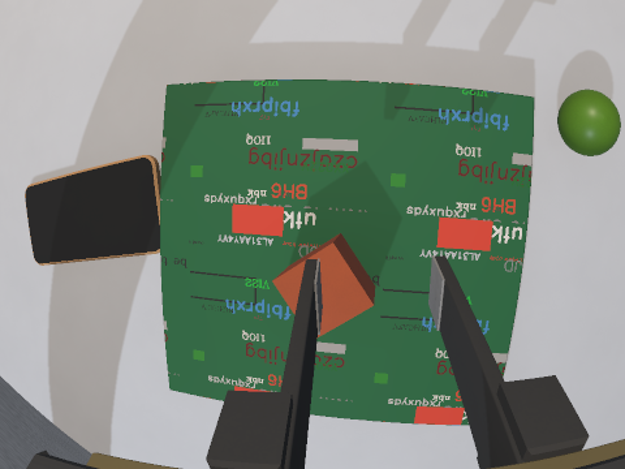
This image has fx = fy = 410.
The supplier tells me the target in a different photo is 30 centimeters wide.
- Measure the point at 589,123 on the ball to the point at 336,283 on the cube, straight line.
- Roughly 17.2 centimeters.
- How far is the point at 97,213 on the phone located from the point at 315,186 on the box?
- Somewhere around 17.9 centimeters.
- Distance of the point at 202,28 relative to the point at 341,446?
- About 33.2 centimeters apart.
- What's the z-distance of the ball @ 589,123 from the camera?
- About 19 centimeters from the camera.
